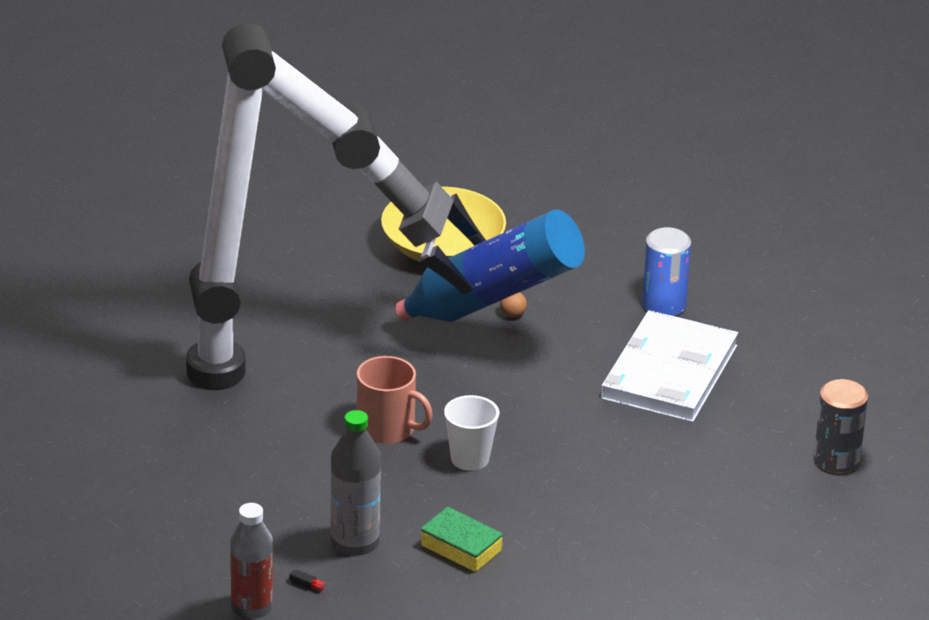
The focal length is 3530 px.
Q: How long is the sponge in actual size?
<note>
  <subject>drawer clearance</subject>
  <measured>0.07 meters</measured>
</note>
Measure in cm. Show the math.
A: Distance from the camera ≈ 477.8 cm
Opposite edges: (428, 522), (494, 555)
Size in the image = √((494 − 428)² + (555 − 522)²) = 74 px
Physical size = distance from the camera × size in the image ÷ focal length = 477.8 × 74 ÷ 3530 = 10.0 cm
